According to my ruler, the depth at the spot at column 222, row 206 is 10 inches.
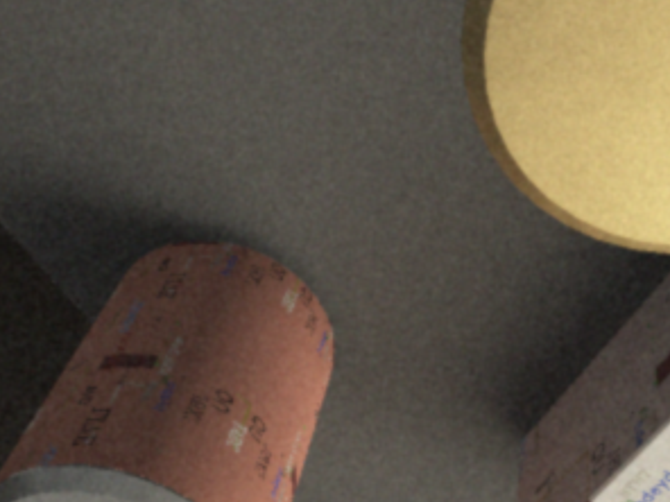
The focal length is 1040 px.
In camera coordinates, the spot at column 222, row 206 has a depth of 10 inches.
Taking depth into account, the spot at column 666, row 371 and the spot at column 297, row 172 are 4 inches apart.
